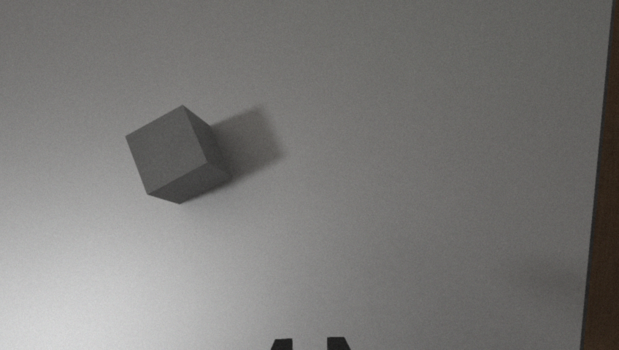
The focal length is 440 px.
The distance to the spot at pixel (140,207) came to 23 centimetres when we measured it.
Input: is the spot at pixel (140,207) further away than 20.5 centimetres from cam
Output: yes
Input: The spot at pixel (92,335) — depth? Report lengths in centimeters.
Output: 22 centimetres
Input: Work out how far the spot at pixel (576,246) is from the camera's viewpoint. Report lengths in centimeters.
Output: 18.8 centimetres
